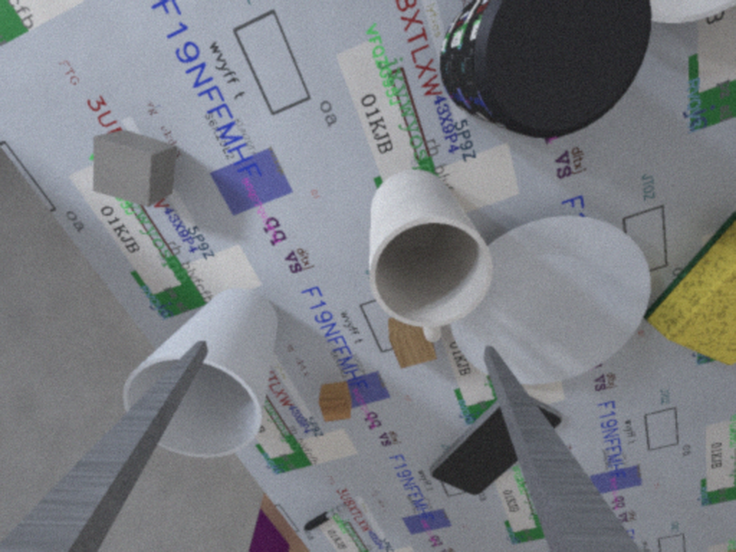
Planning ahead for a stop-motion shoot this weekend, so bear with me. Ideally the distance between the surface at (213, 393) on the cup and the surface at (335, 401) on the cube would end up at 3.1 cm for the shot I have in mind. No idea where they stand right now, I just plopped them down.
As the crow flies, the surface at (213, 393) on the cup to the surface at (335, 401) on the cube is 10.9 cm.
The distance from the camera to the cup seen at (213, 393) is 32.3 cm.
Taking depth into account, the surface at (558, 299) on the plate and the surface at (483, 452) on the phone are 18.9 cm apart.
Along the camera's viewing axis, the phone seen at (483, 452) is 42.2 cm out.
